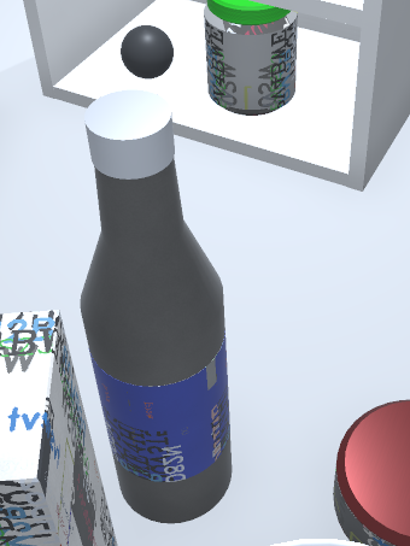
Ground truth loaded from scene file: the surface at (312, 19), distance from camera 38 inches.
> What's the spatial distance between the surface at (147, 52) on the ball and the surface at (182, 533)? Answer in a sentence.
The straight-line distance between the surface at (147, 52) on the ball and the surface at (182, 533) is 19.8 inches.
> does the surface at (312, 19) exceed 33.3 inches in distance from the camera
Yes
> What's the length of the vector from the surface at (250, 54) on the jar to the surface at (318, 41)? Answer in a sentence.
Going straight from the surface at (250, 54) on the jar to the surface at (318, 41) covers 7.4 inches.
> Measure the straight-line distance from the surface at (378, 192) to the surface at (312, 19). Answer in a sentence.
Taking depth into account, the surface at (378, 192) and the surface at (312, 19) are 10.9 inches apart.
